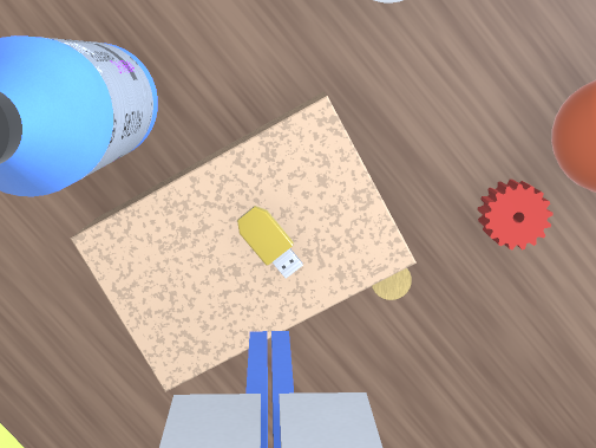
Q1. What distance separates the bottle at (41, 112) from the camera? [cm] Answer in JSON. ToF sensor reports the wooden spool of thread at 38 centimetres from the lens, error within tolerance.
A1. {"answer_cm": 29}

